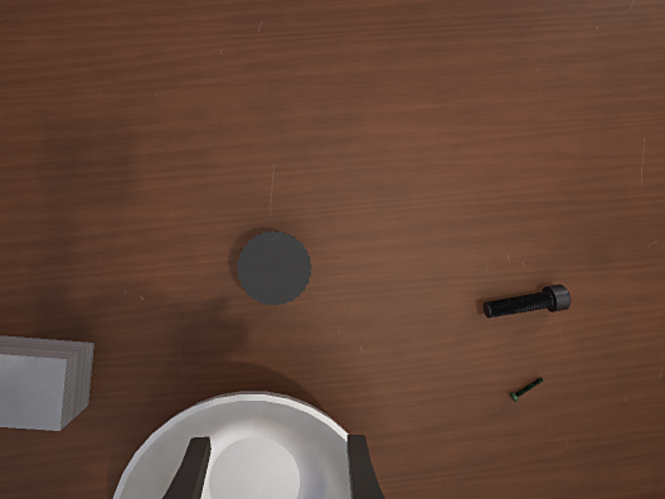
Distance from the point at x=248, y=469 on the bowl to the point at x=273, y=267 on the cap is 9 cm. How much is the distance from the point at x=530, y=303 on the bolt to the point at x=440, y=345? approximately 4.3 cm
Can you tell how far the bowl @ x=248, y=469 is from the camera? approximately 20.3 cm
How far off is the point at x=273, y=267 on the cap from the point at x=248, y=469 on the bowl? 9 cm
